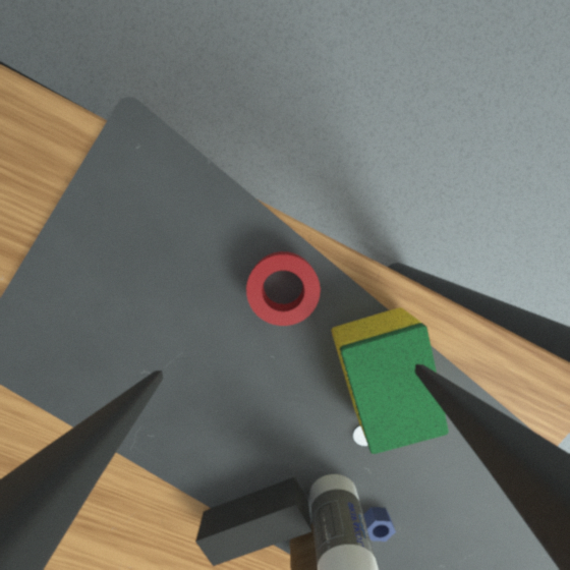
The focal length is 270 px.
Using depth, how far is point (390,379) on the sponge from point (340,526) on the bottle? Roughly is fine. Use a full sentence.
Between point (390,379) on the sponge and point (340,526) on the bottle, the distance is 13 cm.

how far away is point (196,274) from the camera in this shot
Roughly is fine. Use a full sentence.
Measured from the camera, point (196,274) is 22 cm away.

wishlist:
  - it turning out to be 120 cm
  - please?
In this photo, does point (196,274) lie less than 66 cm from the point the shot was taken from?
yes

